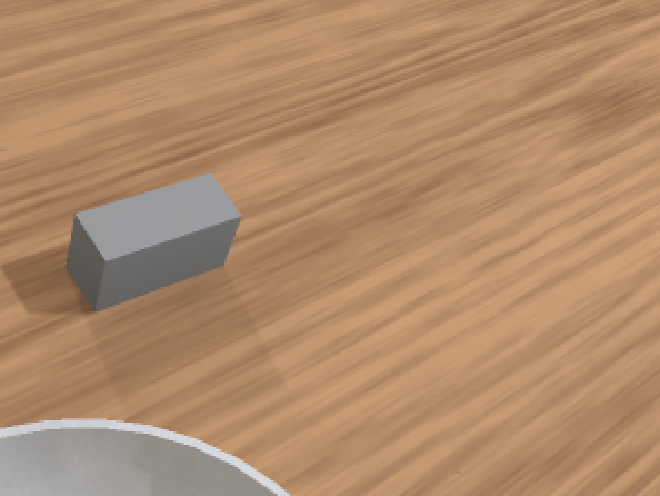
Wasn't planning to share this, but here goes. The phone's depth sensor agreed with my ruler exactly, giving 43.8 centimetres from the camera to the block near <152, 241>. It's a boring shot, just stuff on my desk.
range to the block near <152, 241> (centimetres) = 43.8
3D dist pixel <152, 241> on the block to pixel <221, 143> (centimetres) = 12
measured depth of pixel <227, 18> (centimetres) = 61
